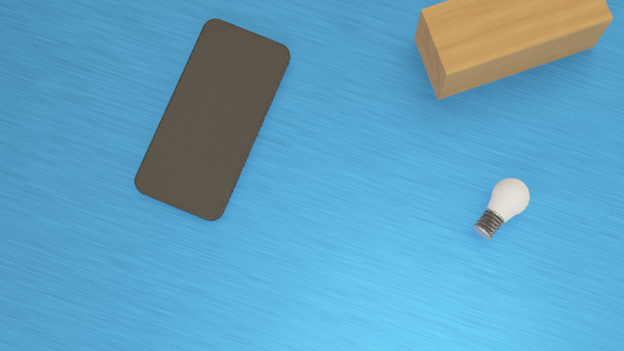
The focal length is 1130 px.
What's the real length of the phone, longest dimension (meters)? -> 0.144 metres
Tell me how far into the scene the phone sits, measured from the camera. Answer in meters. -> 0.84 metres
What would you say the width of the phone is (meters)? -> 0.07 metres
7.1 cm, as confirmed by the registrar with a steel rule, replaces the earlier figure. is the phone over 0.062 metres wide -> yes
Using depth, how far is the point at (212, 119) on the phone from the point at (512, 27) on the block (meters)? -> 0.232 metres
